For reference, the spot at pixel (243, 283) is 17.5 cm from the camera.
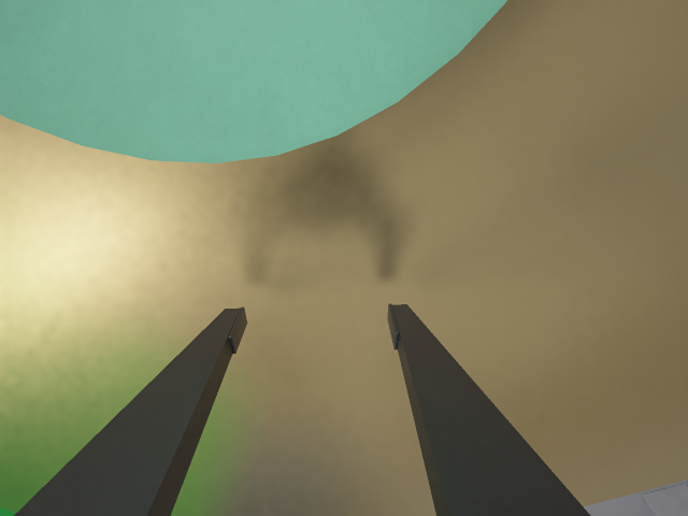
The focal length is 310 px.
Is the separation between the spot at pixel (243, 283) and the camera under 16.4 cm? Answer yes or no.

No.

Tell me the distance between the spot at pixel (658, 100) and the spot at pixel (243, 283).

Roughly 21.4 cm.

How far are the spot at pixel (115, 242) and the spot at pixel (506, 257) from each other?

Roughly 20.9 cm.

